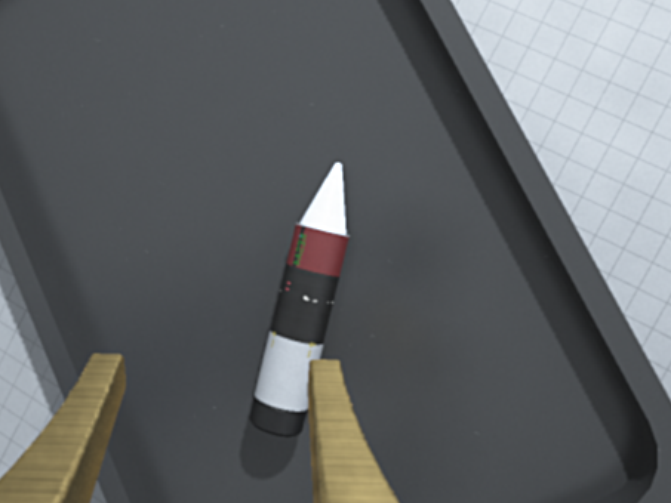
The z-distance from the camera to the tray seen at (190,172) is 21.8 centimeters.
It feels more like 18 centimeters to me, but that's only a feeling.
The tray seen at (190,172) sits 21.8 centimeters from the camera.
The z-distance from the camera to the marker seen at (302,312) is 19.5 centimeters.
